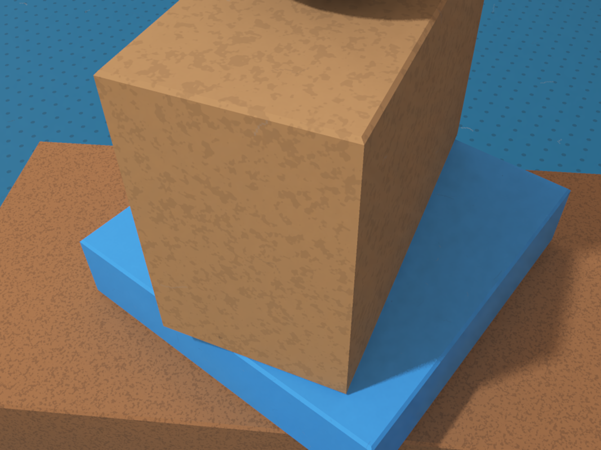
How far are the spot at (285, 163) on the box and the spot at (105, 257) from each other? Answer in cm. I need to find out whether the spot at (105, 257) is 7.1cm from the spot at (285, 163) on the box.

9.4cm.

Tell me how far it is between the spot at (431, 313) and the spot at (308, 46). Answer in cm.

8.2cm.

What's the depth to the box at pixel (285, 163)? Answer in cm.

11cm.

